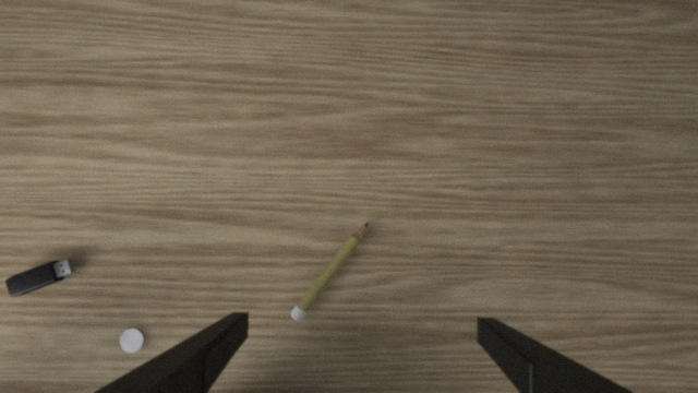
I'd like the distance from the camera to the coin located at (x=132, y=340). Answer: Around 9.3 inches
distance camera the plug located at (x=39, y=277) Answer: Around 9.1 inches
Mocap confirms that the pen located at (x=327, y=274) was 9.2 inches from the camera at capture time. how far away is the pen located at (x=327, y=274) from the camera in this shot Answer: 9.2 inches
